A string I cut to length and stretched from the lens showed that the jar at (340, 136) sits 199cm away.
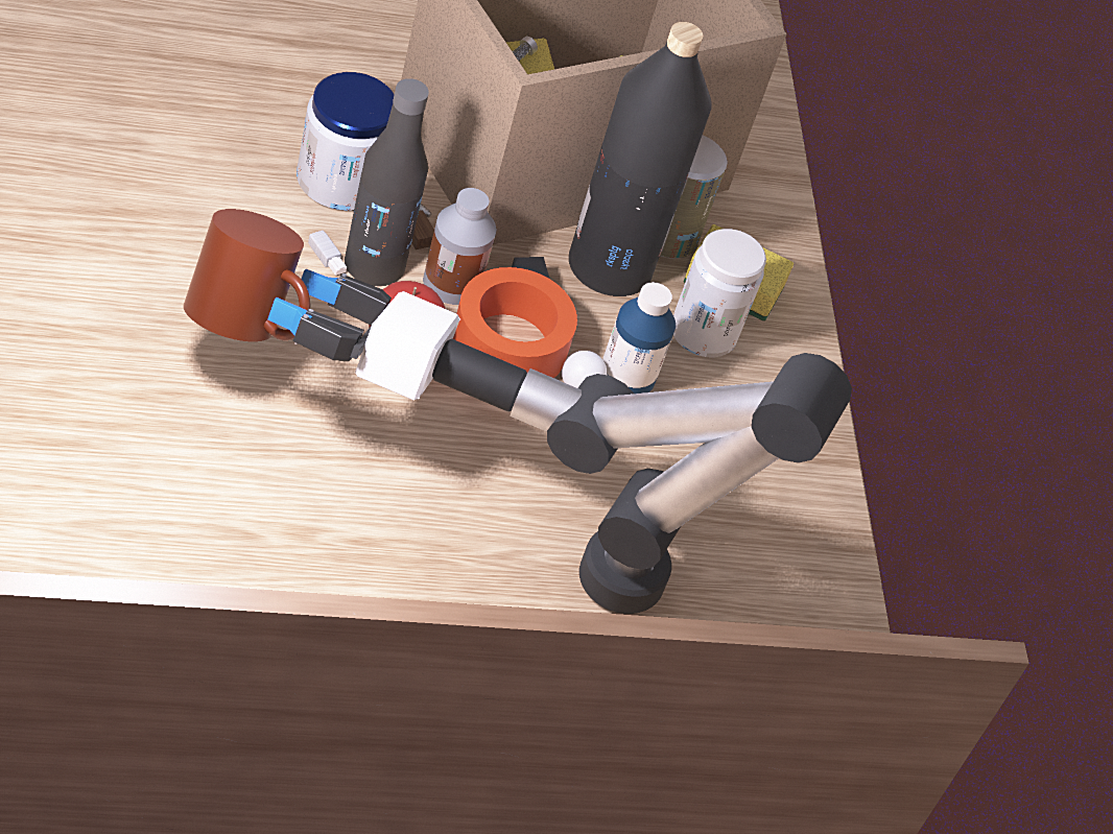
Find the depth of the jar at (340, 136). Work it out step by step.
Depth = 199.0 cm (your figure)
Answer: 199.0 cm
